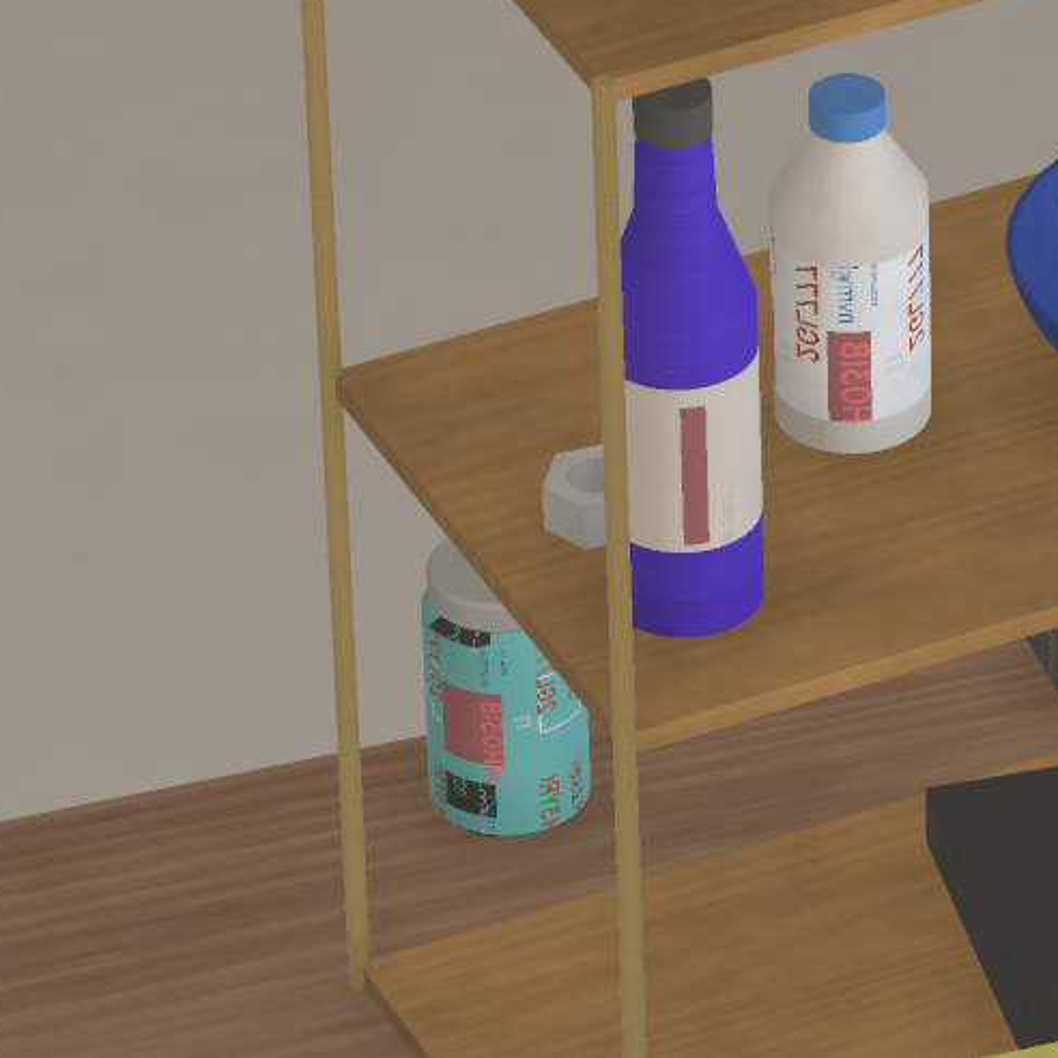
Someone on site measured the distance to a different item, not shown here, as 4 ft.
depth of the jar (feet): 16
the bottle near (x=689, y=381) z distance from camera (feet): 14
